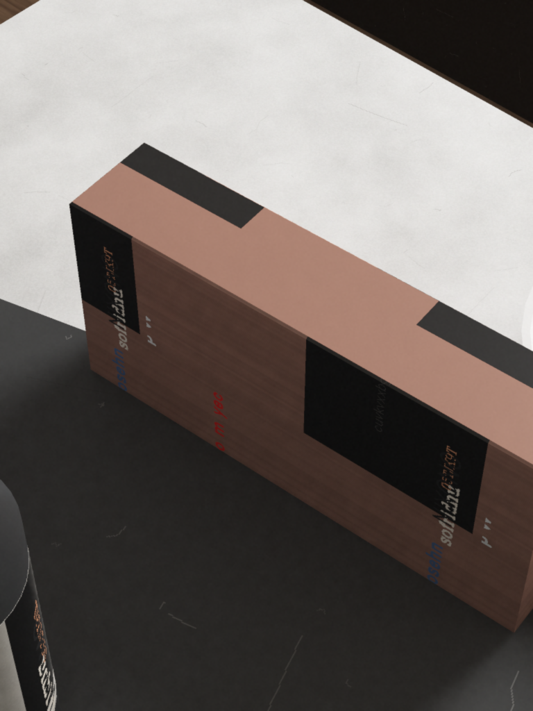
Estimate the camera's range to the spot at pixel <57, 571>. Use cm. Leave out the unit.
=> 53.7
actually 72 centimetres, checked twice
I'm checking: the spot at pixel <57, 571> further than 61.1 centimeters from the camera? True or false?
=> True
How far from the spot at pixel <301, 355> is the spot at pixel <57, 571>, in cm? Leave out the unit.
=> 15.6
